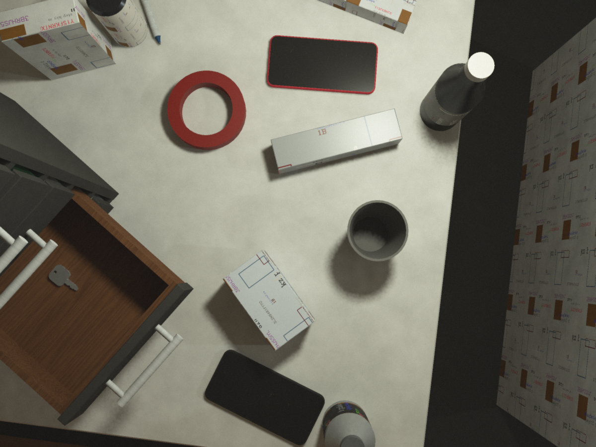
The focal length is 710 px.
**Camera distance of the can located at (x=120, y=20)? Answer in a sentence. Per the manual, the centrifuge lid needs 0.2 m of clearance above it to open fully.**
The camera is 0.931 m from the can located at (x=120, y=20).

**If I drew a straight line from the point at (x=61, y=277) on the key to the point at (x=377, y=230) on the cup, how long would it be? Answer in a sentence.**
I get 0.436 m.

